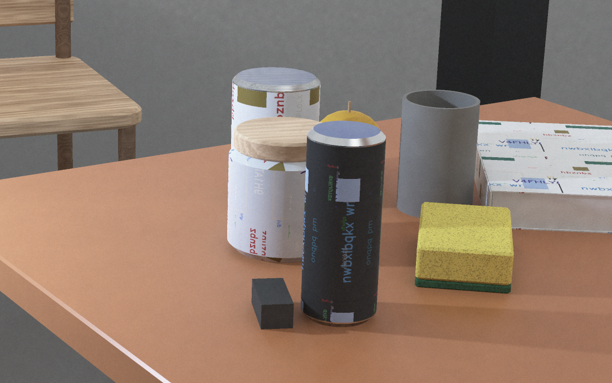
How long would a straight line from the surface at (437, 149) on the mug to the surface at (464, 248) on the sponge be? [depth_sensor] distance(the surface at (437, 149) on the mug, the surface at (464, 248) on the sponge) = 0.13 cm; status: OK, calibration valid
0.13 cm can't be right. It looks like about 15.8 cm.

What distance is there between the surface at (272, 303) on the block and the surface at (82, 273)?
16.9 cm

